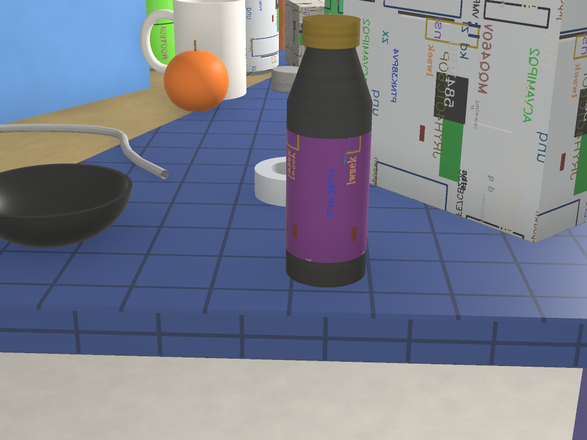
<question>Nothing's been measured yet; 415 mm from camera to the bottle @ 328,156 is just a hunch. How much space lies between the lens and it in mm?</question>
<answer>452 mm</answer>
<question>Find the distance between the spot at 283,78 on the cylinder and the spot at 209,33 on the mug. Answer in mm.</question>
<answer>97 mm</answer>
